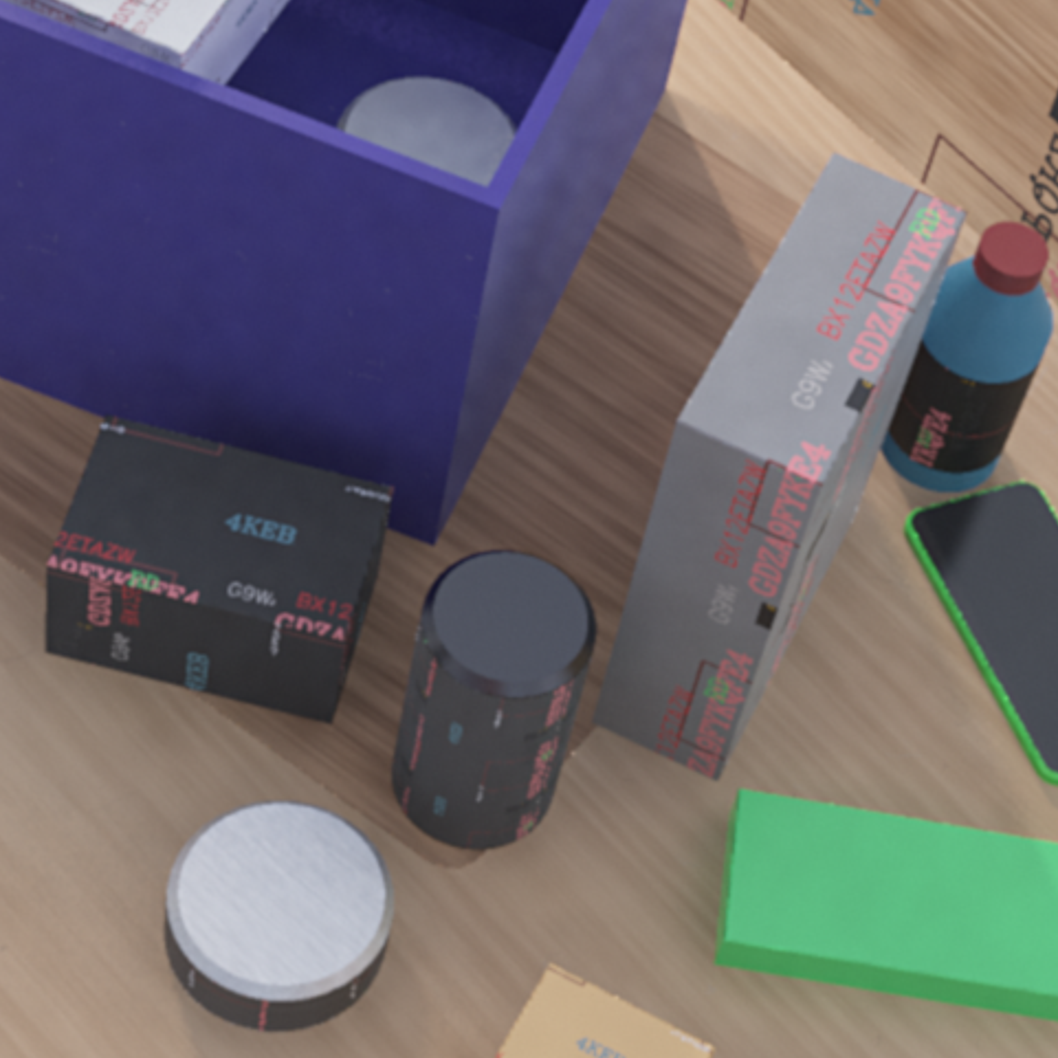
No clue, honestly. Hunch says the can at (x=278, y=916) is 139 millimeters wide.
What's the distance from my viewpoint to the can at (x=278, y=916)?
1189 millimeters
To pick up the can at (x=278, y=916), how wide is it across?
84 millimeters
